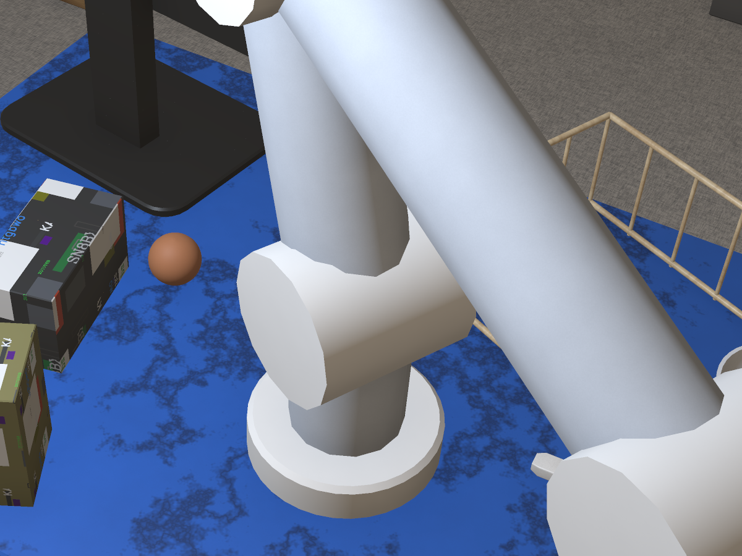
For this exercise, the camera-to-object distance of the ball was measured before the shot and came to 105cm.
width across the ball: 4cm
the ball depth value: 105cm
